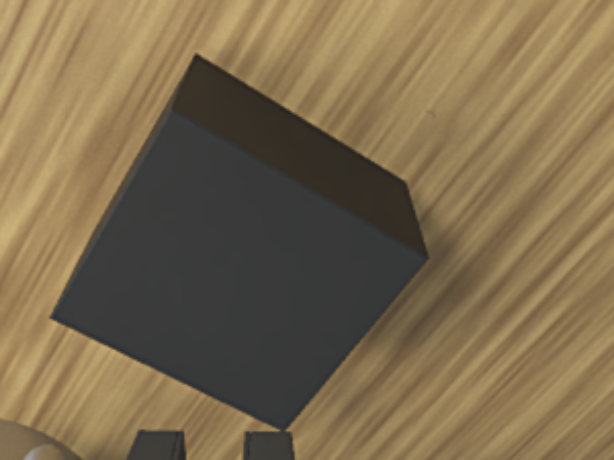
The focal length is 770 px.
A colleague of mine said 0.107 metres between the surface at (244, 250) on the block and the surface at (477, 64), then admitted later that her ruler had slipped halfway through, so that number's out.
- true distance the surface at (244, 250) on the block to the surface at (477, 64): 0.08 metres.
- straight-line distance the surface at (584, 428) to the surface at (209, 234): 0.158 metres.
